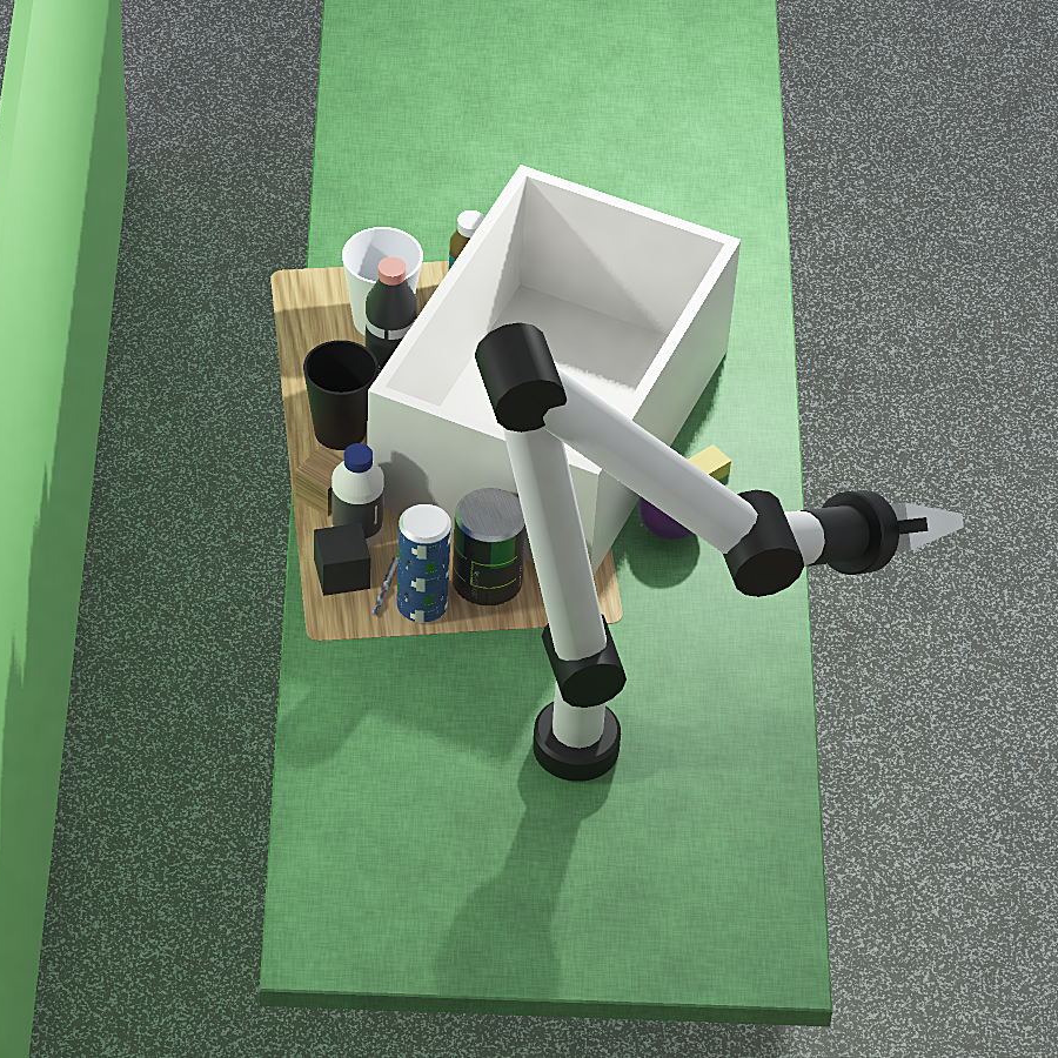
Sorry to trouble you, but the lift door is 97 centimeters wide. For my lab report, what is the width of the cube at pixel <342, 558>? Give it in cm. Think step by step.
Distance from the camera ≈ 389.6 cm
Opposite edges: (315, 563), (369, 555)
Span in the image = √((369 − 315)² + (563 − 555)²) = 55 px
Focal length ≈ 3760 px
Real span = distance from the camera × span in the image ÷ focal length = 389.6 × 55 ÷ 3760 = 5.7 cm
